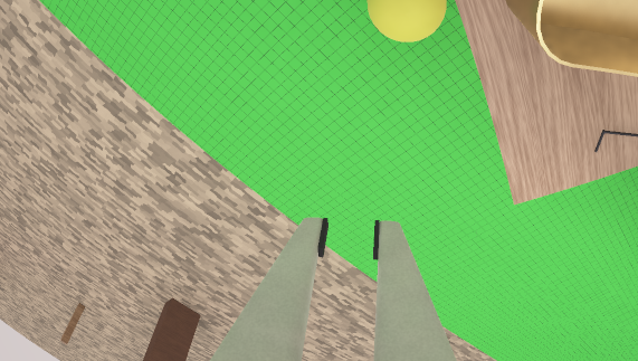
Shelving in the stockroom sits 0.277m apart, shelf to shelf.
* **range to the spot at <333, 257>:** 1.506m
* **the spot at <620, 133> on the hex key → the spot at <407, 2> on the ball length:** 0.263m
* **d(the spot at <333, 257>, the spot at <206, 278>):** 0.609m
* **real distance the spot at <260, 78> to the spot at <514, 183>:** 0.271m
